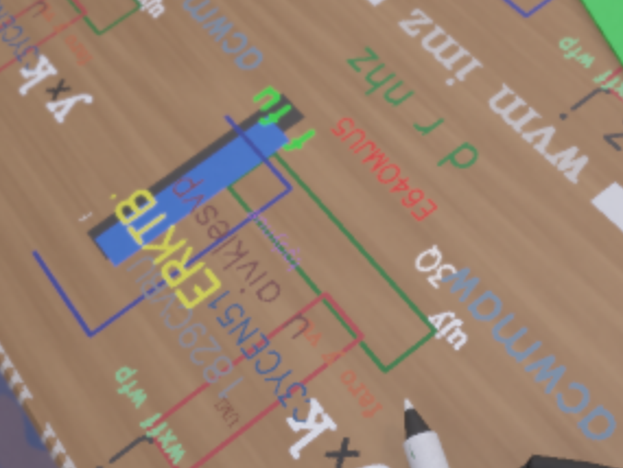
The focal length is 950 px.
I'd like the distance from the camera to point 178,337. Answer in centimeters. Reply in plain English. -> The depth of point 178,337 is 25.8 centimetres.
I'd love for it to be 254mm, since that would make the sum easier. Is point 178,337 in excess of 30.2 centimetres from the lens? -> No.
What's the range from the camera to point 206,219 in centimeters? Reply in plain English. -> The camera is separated from point 206,219 by 27.5 centimetres.
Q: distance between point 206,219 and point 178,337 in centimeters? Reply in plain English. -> From point 206,219 to point 178,337 it is 3.7 centimetres.
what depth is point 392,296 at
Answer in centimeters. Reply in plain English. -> Point 392,296 has a depth from the camera of 24.8 centimetres.
